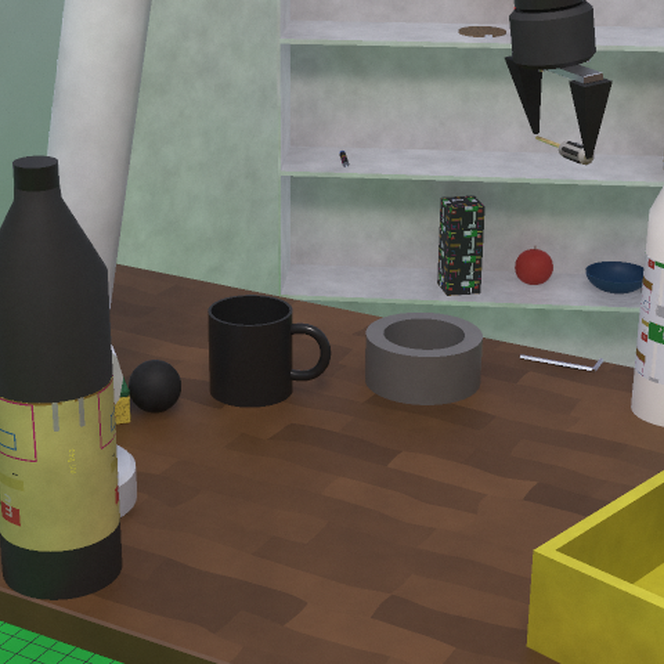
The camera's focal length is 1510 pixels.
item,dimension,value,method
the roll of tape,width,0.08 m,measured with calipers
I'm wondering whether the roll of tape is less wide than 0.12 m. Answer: Yep.
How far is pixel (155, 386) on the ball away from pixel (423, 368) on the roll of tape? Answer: Between pixel (155, 386) on the ball and pixel (423, 368) on the roll of tape, the distance is 0.18 m.
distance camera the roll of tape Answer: The range from the camera to the roll of tape is 1.04 m.
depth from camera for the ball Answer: The z-distance from the camera to the ball is 1.01 m.
